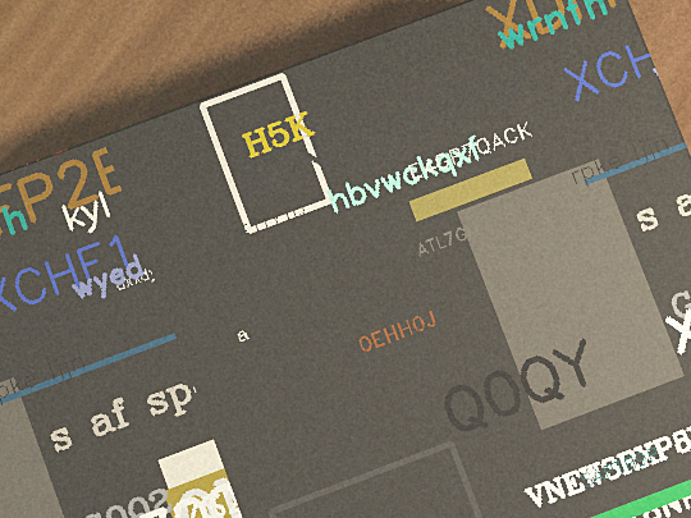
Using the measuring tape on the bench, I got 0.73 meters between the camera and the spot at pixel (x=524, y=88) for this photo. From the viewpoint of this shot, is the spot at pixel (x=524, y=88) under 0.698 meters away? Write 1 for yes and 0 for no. 0
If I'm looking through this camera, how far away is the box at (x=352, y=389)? Depth: 0.72 meters.
